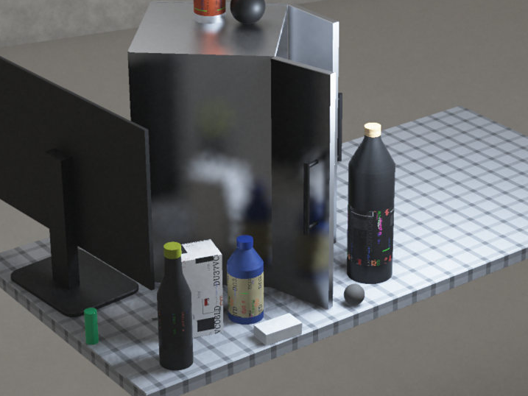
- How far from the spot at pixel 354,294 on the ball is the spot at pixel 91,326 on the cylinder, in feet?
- Just about 1.6 feet.
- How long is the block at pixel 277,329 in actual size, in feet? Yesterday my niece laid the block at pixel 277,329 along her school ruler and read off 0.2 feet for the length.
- 0.2 feet, going by the figure you gave.
